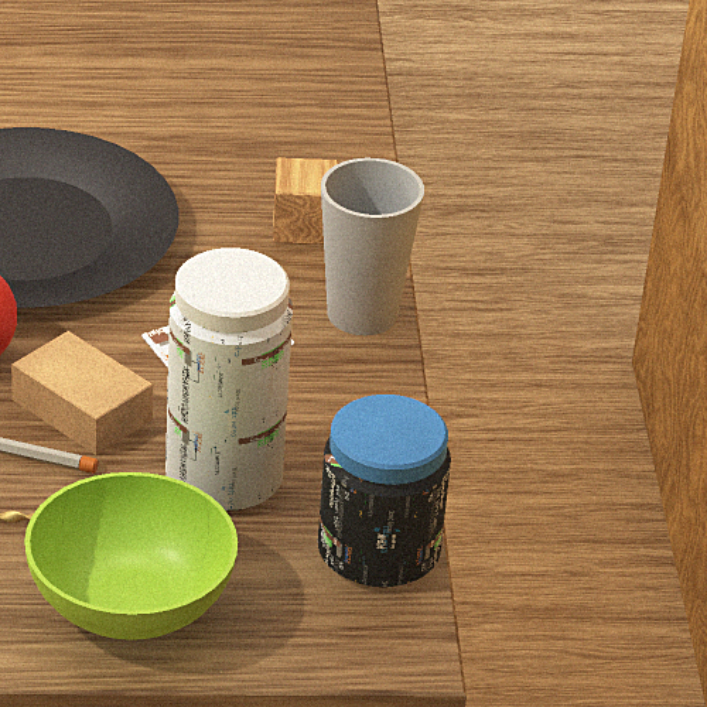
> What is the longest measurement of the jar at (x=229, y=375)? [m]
0.16m
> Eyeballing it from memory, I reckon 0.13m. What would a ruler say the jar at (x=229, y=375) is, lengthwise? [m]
0.16m
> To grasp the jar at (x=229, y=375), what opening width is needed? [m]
0.07m
